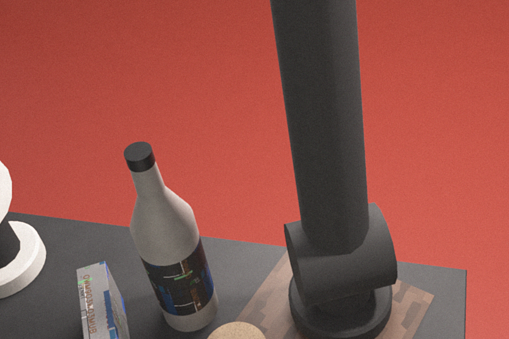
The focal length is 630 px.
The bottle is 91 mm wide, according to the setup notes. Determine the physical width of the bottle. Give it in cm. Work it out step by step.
True size = 9.1 cm (from the question)
Answer: 9.1 cm
